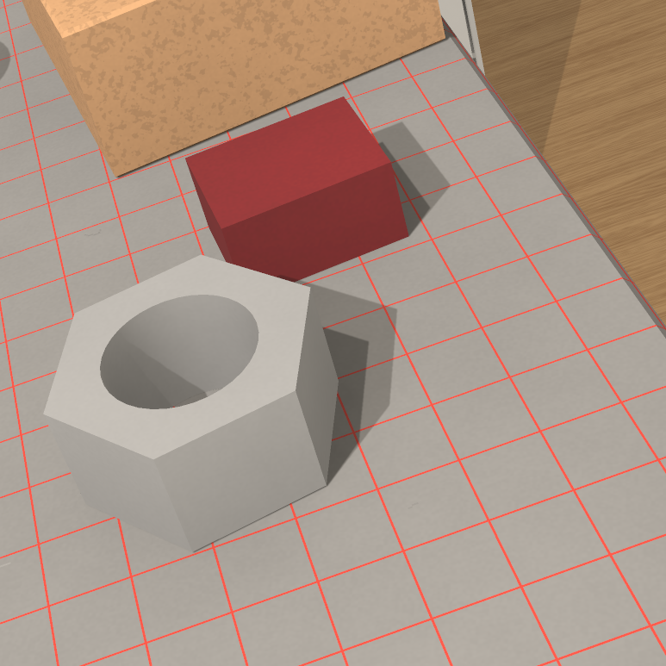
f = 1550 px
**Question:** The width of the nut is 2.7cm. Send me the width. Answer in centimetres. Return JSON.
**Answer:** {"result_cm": 2.7}

